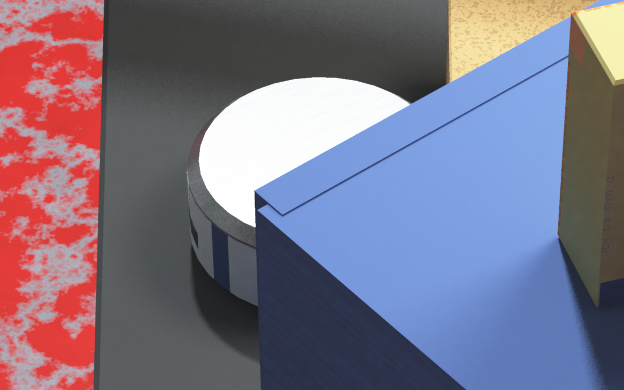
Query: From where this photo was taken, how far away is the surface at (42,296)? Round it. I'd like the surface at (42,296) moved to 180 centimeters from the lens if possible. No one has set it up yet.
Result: 222 centimeters
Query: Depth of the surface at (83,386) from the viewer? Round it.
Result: 215 centimeters
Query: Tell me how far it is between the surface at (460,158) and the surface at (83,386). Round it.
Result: 141 centimeters
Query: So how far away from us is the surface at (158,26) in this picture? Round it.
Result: 105 centimeters
